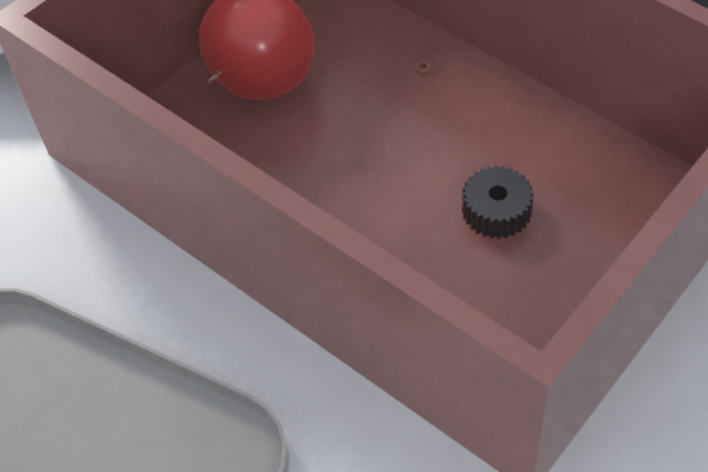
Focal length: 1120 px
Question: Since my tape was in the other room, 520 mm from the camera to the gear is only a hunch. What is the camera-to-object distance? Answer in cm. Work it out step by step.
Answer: Physical size ≈ 4.2 cm
Edge pixels: (462, 202), (531, 202)
Size in the image = 531 − 462 = 69 px
Depth = focal length × physical size / size in the image = 1120 × 4.2 / 69 = 68.2 cm
